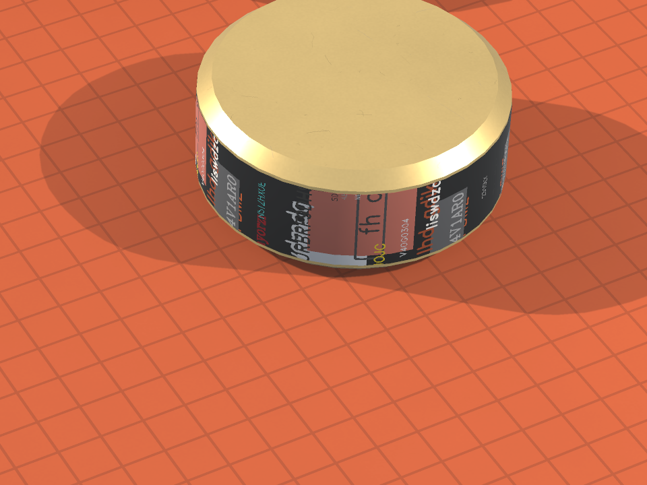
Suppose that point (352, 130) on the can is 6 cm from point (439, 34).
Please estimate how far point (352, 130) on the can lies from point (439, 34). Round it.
6 cm
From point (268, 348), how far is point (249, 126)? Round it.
8 cm
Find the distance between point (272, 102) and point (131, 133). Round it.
7 cm
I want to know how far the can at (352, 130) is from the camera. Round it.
111 cm
